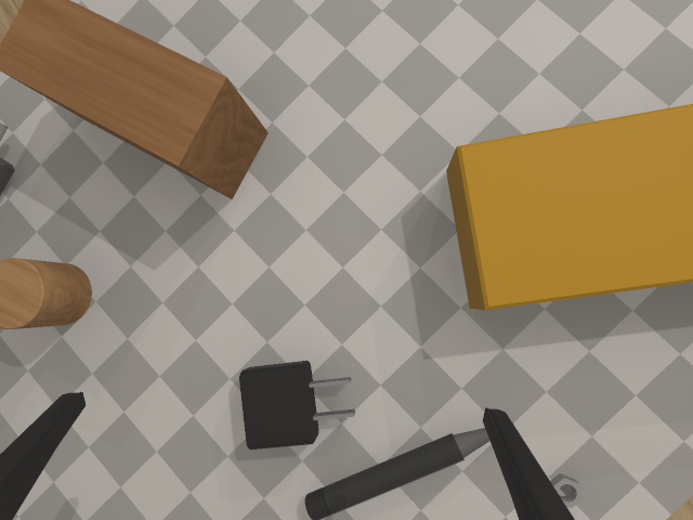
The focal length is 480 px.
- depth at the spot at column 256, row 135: 199 millimeters
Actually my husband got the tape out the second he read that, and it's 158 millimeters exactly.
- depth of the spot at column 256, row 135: 158 millimeters
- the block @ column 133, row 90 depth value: 126 millimeters
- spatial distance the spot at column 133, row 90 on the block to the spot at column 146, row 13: 69 millimeters
